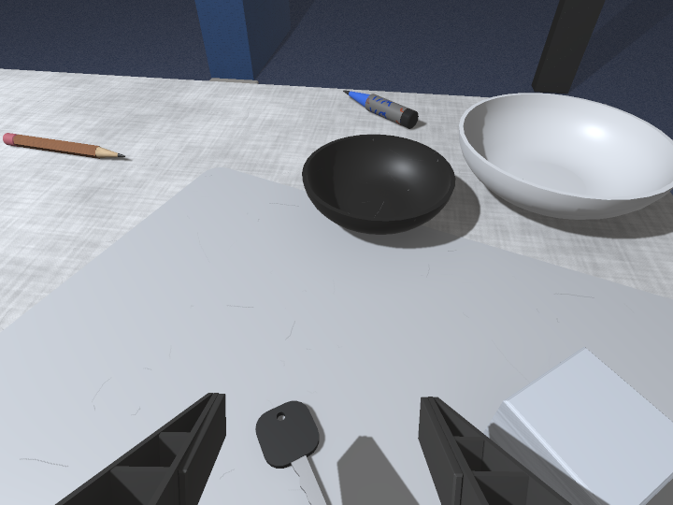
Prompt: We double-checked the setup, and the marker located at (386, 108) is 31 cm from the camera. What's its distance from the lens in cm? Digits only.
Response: 31

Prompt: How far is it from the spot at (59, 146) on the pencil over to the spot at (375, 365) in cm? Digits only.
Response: 26.1

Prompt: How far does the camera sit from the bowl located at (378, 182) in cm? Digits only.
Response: 25.3

